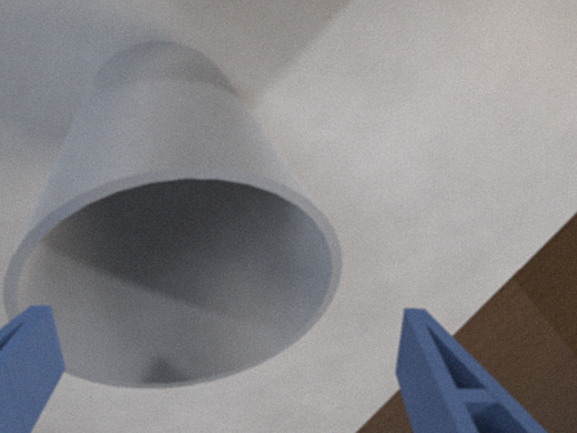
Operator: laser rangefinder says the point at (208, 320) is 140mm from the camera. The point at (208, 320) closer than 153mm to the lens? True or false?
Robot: true
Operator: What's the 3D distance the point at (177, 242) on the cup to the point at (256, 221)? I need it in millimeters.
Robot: 30
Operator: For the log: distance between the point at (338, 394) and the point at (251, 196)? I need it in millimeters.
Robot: 246
